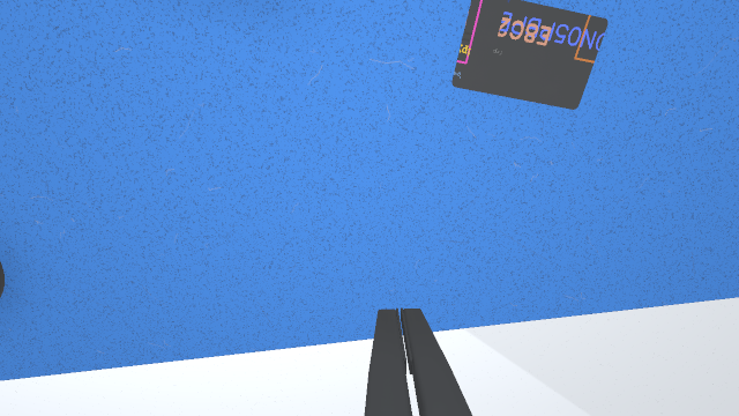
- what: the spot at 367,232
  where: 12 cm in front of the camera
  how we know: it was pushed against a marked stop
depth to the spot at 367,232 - 12 cm
